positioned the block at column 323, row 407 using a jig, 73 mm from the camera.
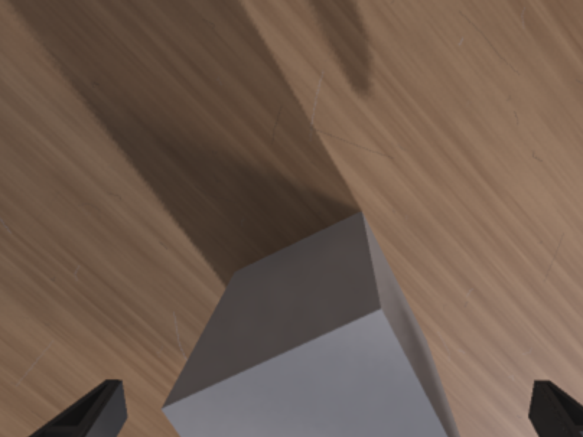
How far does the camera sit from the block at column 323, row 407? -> The block at column 323, row 407 has a depth from the camera of 73 mm.
